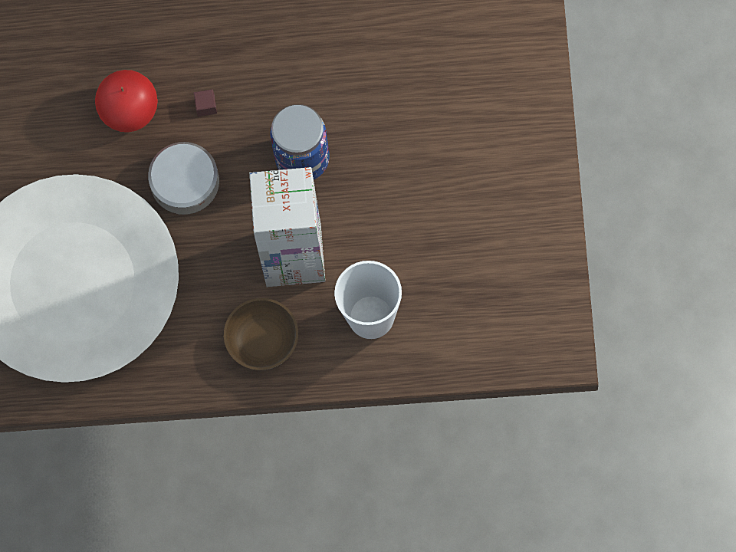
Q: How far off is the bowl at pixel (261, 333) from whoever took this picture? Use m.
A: 3.52
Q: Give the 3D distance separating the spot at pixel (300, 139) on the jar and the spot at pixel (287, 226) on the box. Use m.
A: 0.18
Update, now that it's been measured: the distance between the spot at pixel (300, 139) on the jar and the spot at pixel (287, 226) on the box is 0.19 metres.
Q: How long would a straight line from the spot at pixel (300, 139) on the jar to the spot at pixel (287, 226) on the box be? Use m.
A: 0.19
